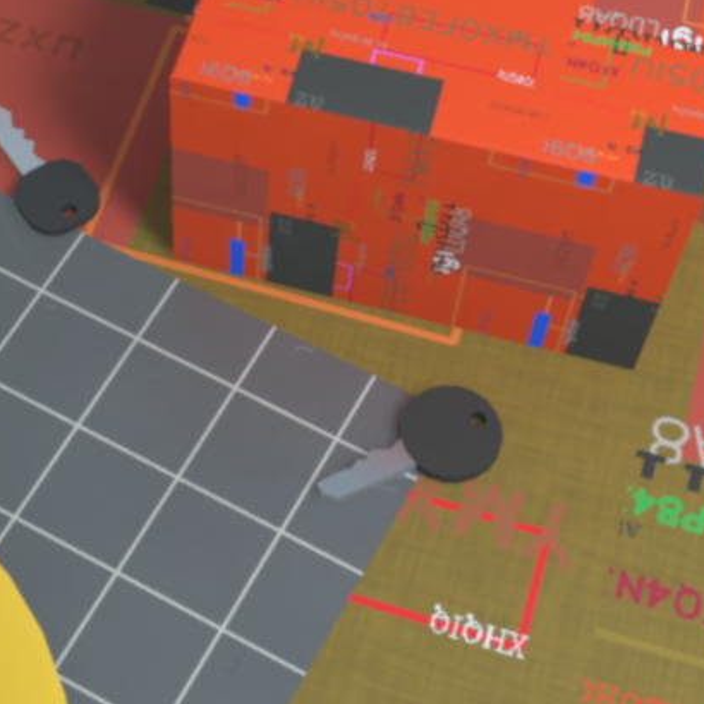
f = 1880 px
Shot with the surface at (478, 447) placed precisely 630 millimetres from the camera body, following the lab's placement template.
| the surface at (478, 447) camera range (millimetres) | 630 |
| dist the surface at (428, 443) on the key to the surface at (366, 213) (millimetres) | 80 |
